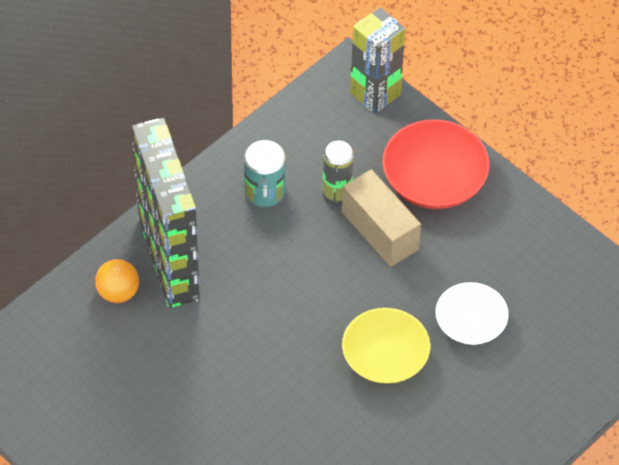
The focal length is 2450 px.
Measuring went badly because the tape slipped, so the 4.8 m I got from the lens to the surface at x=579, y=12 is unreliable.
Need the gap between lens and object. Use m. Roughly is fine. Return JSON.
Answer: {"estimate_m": 5.7}
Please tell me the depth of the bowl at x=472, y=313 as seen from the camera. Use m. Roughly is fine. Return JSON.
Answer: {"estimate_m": 4.3}
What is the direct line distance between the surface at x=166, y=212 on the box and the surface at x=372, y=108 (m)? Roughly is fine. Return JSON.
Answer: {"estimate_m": 0.6}
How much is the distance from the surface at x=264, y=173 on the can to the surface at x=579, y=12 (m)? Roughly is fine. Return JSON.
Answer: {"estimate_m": 1.5}
